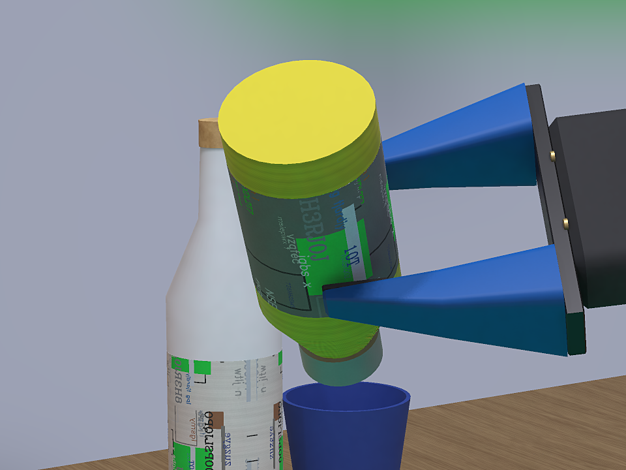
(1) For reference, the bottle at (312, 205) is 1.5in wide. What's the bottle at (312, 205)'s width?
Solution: 1.5in
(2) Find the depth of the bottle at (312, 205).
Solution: 17.5in
